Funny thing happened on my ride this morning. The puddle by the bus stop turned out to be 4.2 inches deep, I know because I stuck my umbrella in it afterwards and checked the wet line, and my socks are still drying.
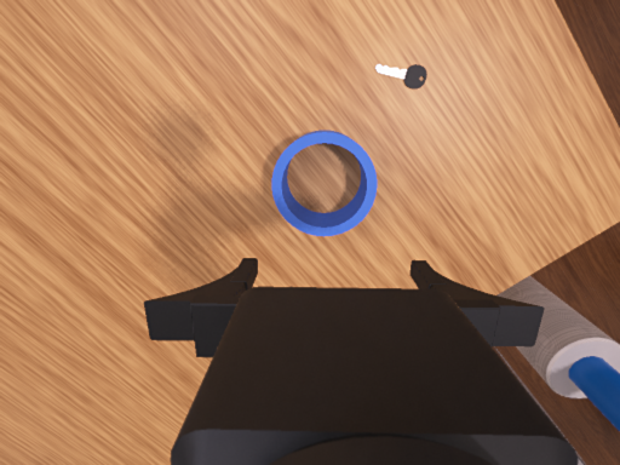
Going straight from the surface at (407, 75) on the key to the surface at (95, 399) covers 22.2 inches.
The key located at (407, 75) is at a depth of 11.5 inches.
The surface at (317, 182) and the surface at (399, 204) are 3.5 inches apart.
